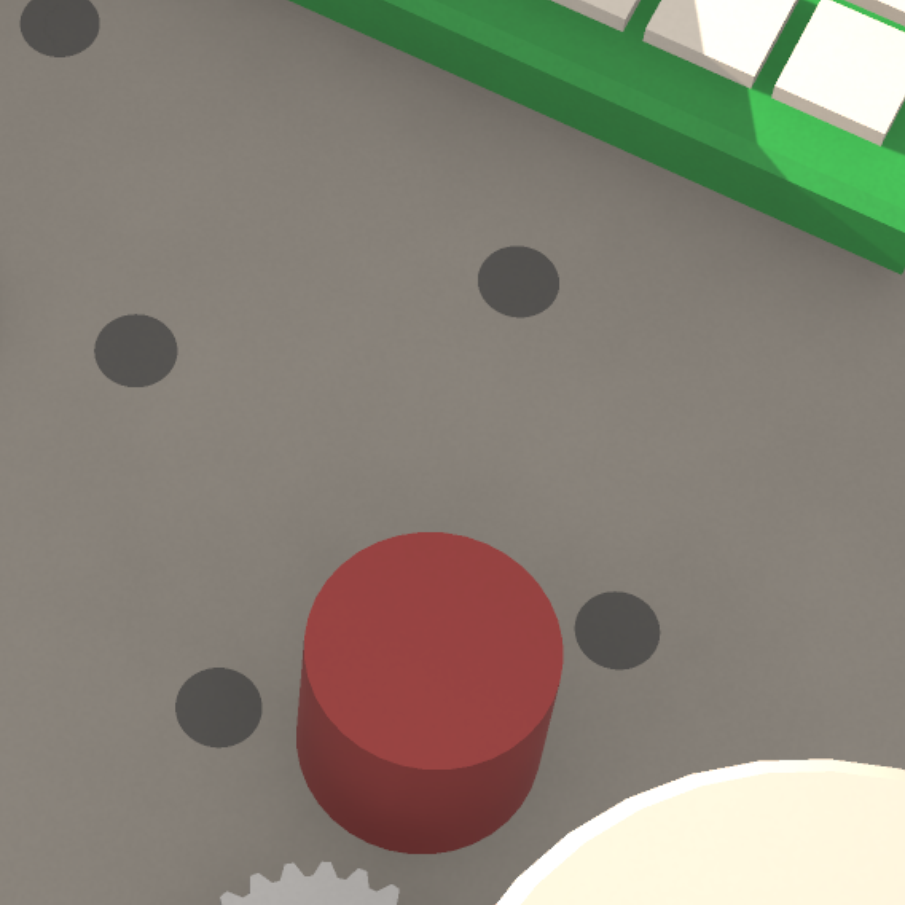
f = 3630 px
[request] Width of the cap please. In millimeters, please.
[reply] approximately 30 mm
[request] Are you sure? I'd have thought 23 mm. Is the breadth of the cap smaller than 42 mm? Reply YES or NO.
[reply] YES
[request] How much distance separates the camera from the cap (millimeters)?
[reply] approximately 433 mm
